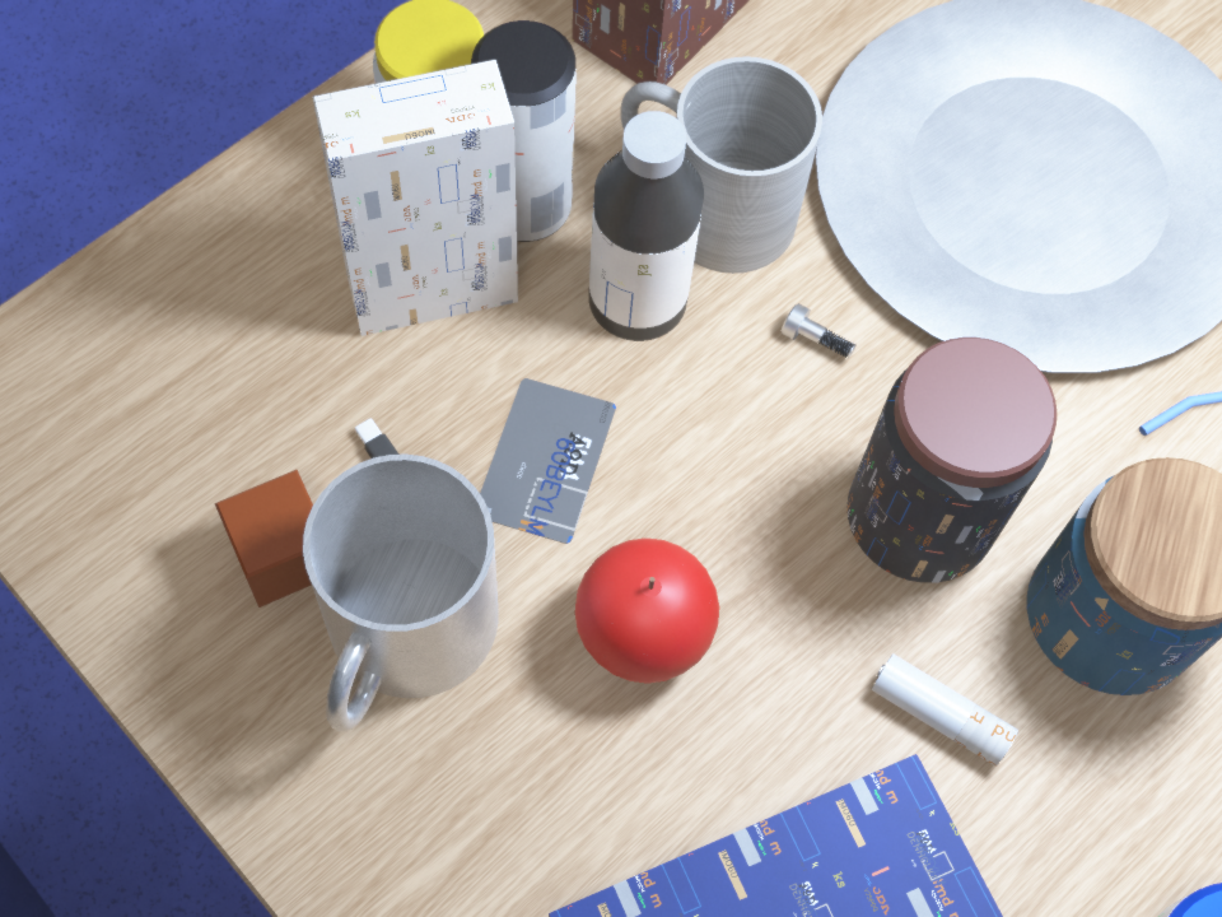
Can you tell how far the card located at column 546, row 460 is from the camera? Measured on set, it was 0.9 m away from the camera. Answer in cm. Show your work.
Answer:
Distance from the camera = 90.0 cm (from the question)
Answer: 90.0 cm
